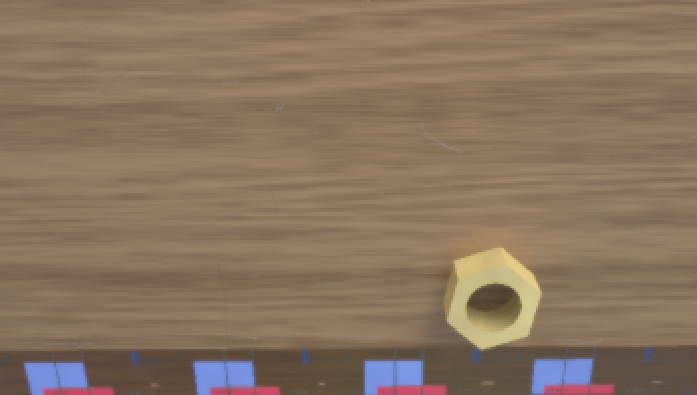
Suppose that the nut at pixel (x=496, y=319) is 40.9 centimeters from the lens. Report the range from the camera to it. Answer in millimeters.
Based on your figure, 409 mm.
